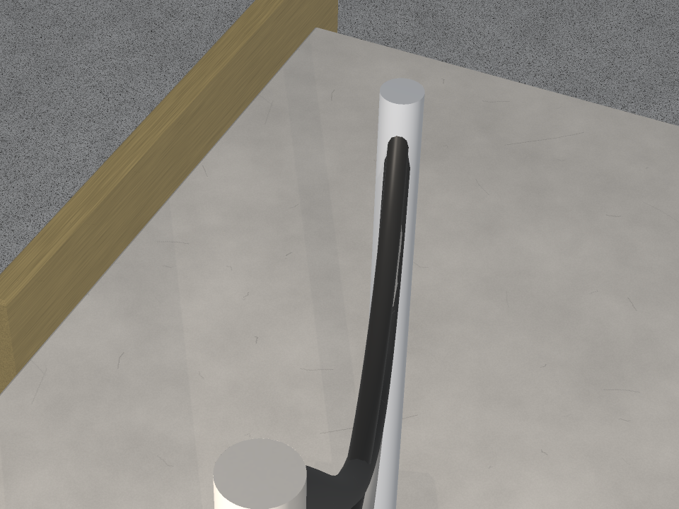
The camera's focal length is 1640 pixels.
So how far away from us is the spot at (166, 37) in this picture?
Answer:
258 cm
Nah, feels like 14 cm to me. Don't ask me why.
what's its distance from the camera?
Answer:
258 cm
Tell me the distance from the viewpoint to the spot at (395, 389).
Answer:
59.9 cm
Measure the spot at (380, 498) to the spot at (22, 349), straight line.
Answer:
120.1 cm
